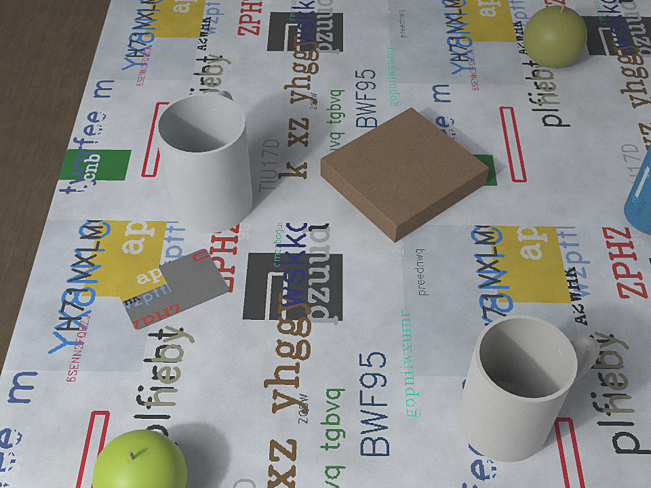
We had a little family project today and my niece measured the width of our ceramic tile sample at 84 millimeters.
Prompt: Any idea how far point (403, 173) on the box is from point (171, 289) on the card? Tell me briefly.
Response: 238 millimeters

